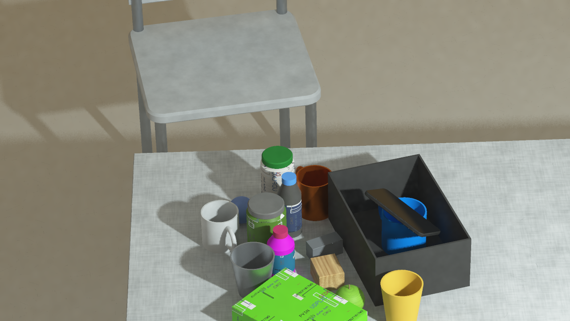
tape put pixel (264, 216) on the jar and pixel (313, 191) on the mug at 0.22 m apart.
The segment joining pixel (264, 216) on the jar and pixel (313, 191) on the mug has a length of 0.22 m.
